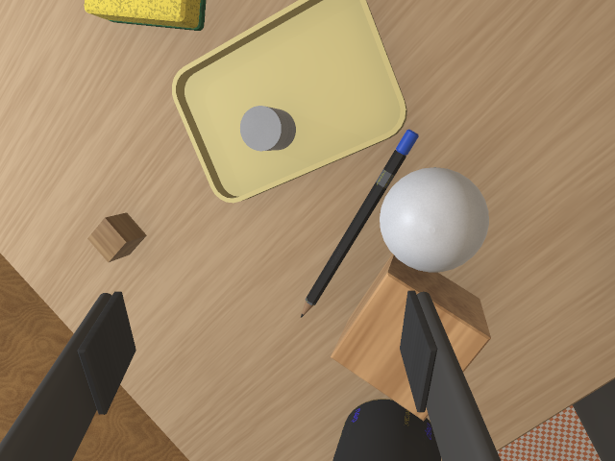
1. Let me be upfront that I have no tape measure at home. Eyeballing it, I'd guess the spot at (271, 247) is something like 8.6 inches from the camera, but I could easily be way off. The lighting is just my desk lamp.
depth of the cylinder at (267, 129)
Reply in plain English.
Somewhere near 9.8 inches.
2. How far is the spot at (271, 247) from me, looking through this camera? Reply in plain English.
About 11.7 inches.
